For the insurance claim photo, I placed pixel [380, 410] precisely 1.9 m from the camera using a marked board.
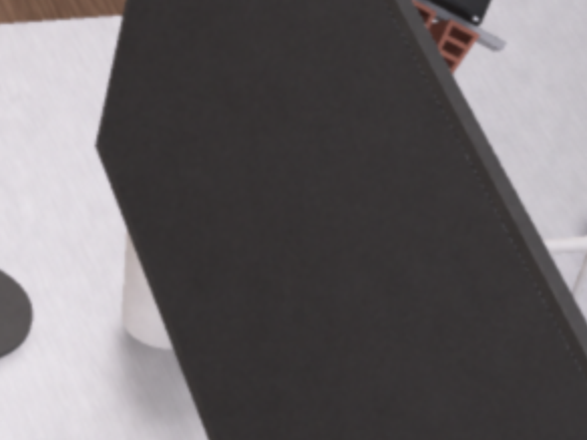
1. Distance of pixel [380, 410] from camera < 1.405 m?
No
